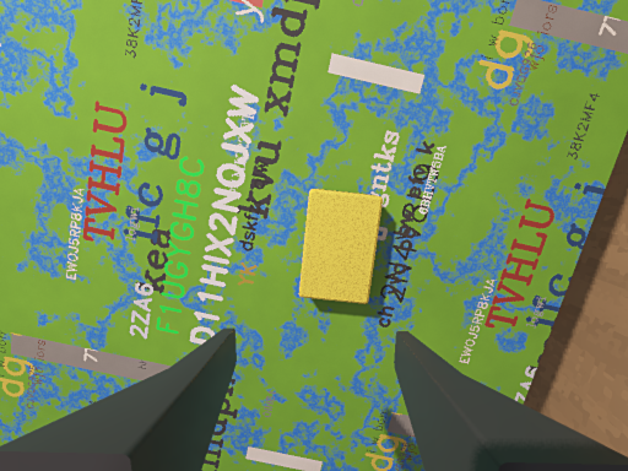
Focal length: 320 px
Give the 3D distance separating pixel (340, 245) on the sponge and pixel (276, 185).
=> around 75 mm
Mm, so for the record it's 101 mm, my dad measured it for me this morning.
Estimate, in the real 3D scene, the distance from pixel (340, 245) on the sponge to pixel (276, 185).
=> 101 mm
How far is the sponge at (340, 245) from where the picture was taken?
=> around 332 mm
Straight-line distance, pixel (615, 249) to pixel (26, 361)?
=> around 1145 mm
